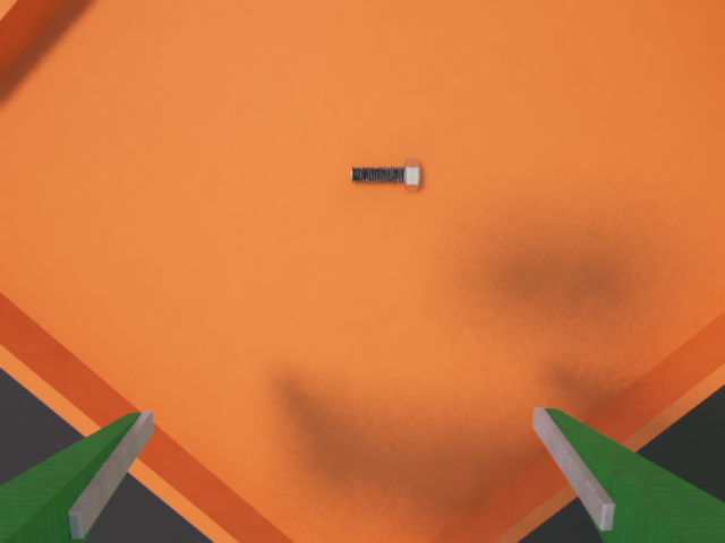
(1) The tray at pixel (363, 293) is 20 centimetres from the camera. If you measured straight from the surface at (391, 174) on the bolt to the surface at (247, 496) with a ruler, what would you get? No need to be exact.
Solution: 13 centimetres
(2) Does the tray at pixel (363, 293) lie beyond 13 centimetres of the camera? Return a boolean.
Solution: True
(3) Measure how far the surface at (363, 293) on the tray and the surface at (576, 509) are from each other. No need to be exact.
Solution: It comes to 13 centimetres.
